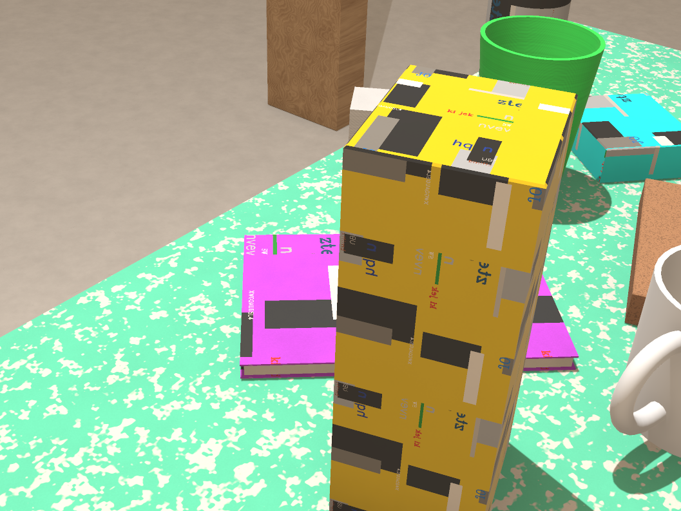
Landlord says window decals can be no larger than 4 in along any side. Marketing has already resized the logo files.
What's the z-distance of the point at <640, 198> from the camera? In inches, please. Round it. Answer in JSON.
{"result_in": 24}
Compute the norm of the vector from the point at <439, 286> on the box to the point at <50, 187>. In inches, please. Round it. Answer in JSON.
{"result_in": 86}
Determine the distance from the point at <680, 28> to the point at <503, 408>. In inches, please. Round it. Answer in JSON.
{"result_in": 142}
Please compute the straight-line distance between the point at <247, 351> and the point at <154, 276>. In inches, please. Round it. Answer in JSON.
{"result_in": 4}
